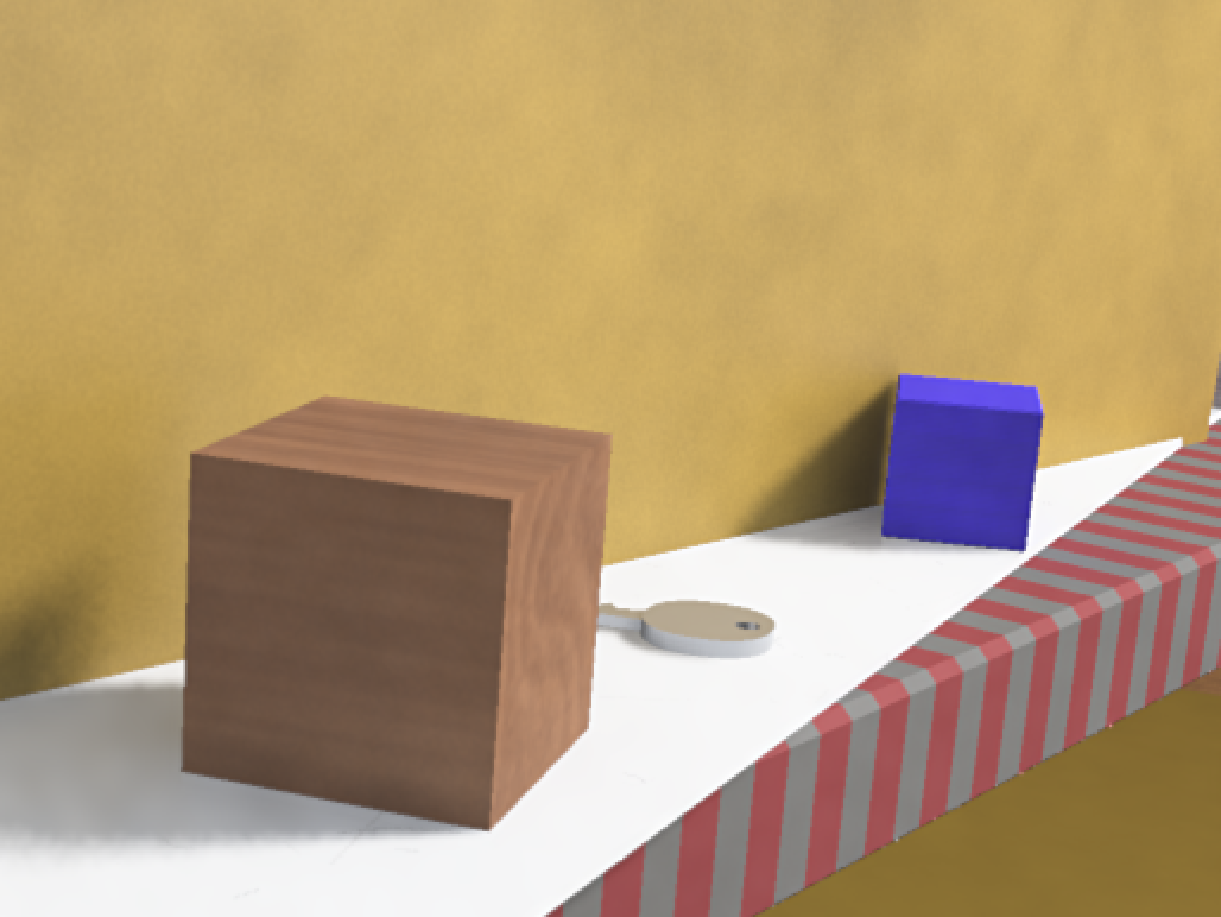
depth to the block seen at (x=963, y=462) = 415 mm
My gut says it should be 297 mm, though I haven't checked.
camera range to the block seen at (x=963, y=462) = 415 mm
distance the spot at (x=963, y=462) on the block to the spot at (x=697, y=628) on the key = 91 mm
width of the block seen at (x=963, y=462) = 27 mm
